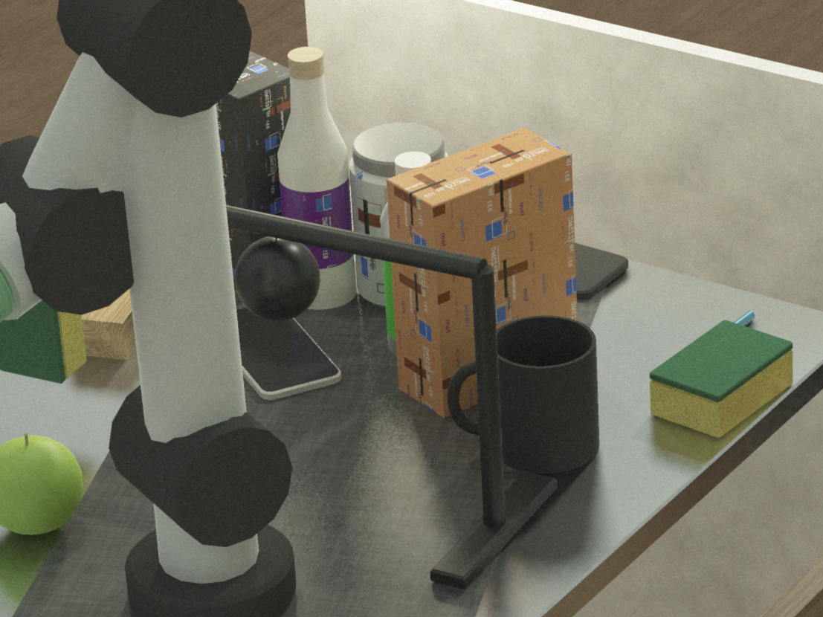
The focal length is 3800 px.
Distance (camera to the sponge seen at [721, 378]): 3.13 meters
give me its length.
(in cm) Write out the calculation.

Depth ≈ 313.0 cm (your figure)
Edge pixels: (665, 418), (778, 337)
Size in pixels = √((778 - 665)² + (418 - 337)²) = 139 px
Actual size = depth · size in pixels / focal length = 313.0 · 139 / 3800 = 11.4 cm
